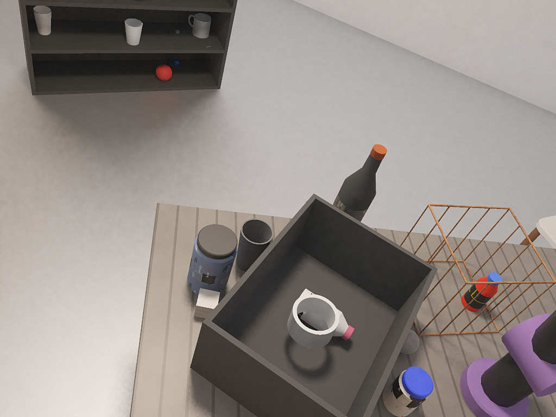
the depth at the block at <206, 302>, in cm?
98.7 centimetres.
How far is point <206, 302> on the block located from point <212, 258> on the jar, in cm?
10.1 centimetres.
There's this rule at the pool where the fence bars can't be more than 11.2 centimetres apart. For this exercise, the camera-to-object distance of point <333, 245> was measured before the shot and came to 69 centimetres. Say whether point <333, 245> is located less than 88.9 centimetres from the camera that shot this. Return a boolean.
True
